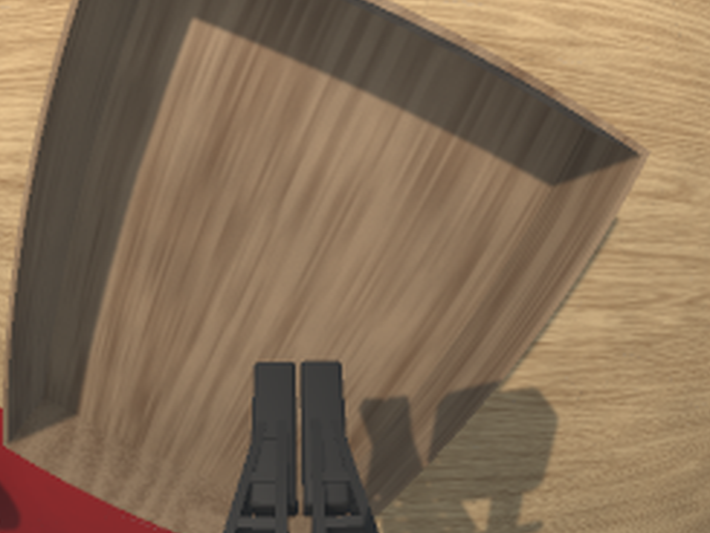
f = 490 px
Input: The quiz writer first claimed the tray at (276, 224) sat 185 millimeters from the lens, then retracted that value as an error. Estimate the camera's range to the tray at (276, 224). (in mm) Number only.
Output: 186
